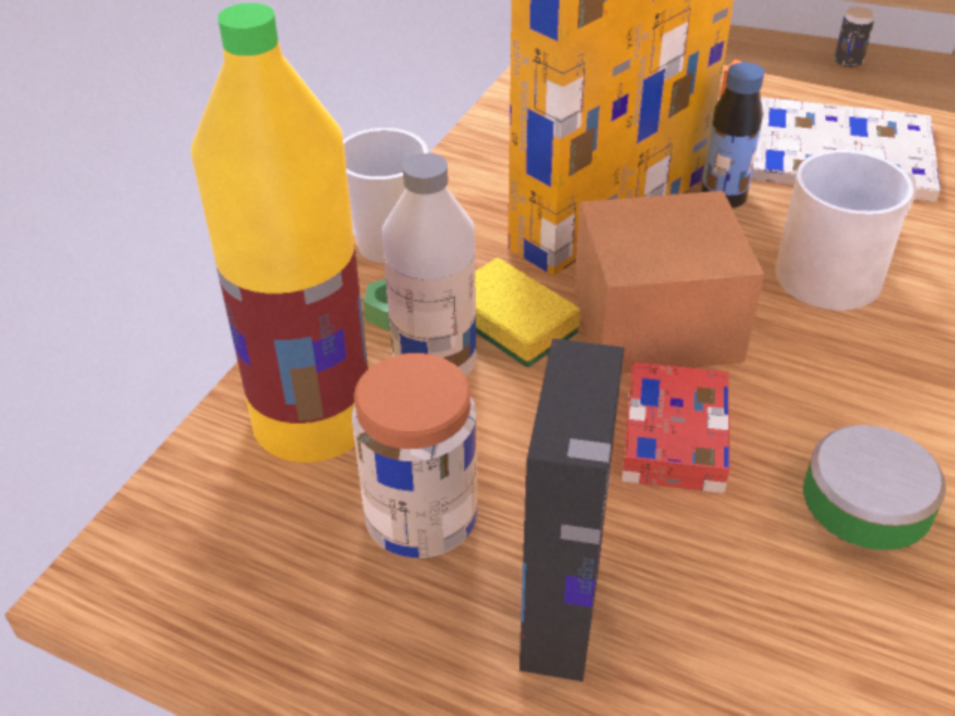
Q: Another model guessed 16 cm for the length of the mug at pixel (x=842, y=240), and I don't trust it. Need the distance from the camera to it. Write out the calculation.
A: True span ≈ 12.8 cm
Opposite edges: (815, 306), (865, 154)
Apparent span = √((865 - 815)² + (306 - 154)²) = 160 px
Focal length ≈ 1080 px
Distance from the camera = focal length · true span / apparent span = 1080 · 12.8 / 160 = 86.4 cm
